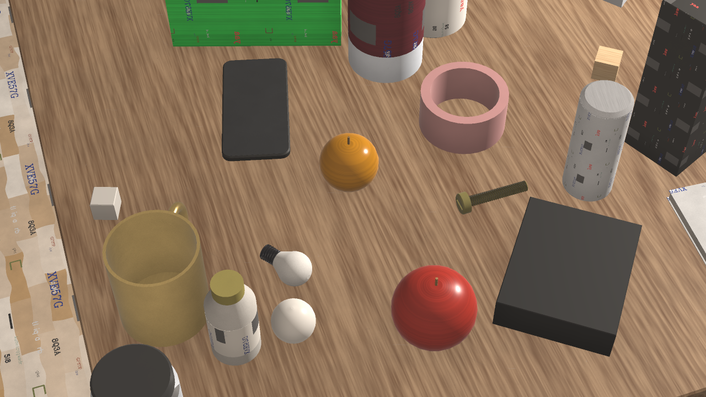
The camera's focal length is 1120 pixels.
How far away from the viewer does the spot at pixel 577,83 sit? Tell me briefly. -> Roughly 129.8cm from the viewpoint.
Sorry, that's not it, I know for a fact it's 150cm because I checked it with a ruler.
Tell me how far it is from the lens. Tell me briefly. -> Depth: 150cm.
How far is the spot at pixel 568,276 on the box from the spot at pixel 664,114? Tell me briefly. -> It comes to 25.5cm.
